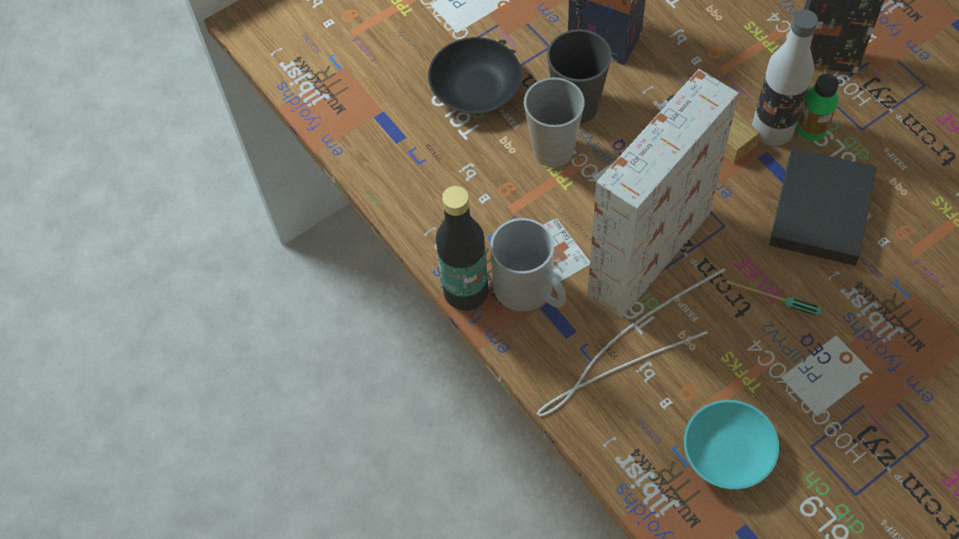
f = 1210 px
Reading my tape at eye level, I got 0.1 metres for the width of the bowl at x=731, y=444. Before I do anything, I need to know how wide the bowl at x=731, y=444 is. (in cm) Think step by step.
Real size = 10.0 cm, as given
Answer: 10.0 cm
